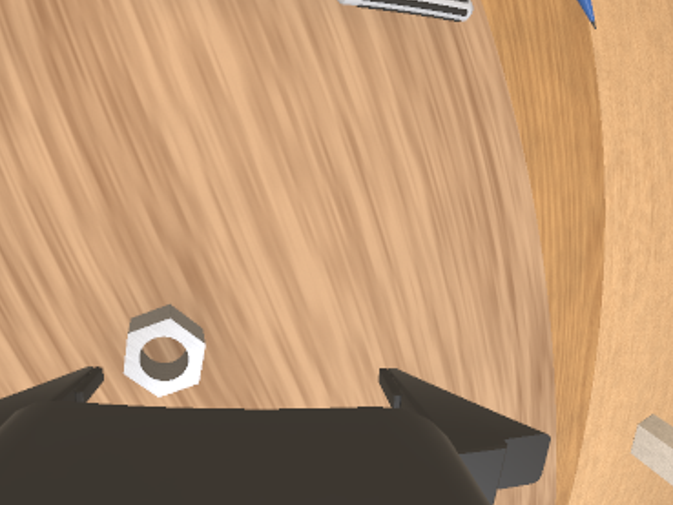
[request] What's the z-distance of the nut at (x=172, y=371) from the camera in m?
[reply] 0.195
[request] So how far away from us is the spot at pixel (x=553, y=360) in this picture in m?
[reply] 0.284
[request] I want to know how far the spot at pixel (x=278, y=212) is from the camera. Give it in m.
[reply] 0.202
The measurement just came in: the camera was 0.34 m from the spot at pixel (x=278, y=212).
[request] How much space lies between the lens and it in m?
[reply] 0.34
